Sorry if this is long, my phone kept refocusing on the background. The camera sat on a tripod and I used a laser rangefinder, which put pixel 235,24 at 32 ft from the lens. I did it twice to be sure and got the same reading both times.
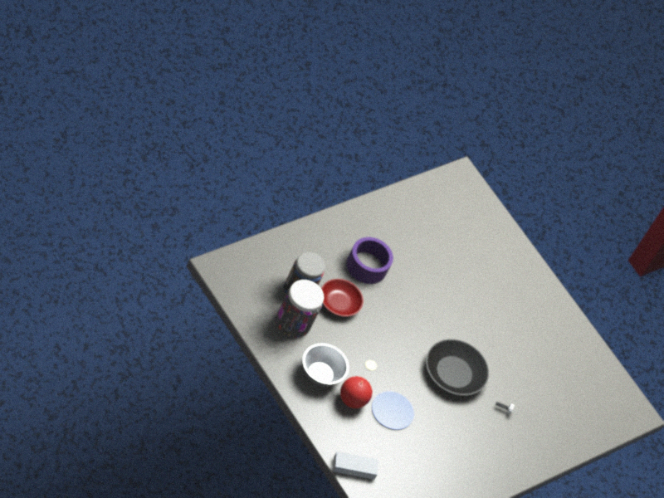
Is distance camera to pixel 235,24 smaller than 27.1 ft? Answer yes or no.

No

